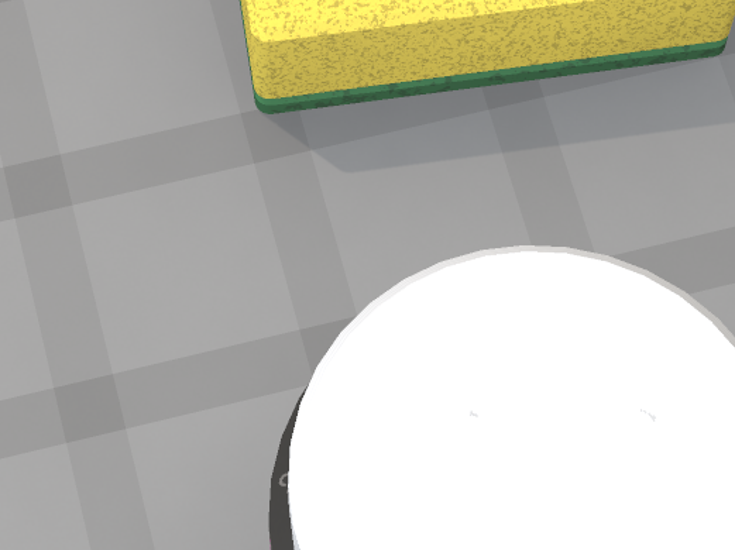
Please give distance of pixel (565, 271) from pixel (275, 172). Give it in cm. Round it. 14
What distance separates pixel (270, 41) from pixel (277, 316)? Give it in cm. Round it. 6
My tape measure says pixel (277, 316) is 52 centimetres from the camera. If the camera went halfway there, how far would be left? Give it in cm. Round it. 26
